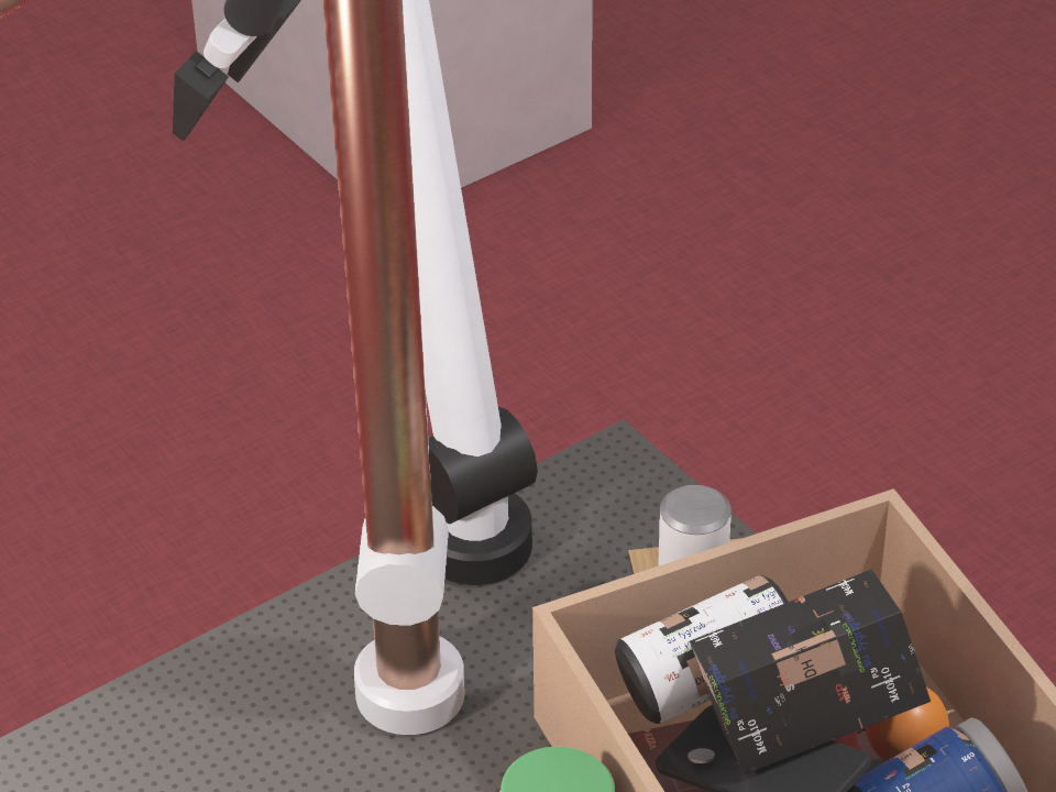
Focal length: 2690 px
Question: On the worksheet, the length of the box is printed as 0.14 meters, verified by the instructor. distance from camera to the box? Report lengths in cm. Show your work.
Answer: True size ≈ 14.0 cm (from the question)
Edge pixels: (714, 708), (908, 632)
Size in the image = sqrt((908 - 714)^2 + (708 - 632)^2) = 208 px
Depth = focal length * true size / size in the image = 2690 * 14.0 / 208 = 181.1 cm
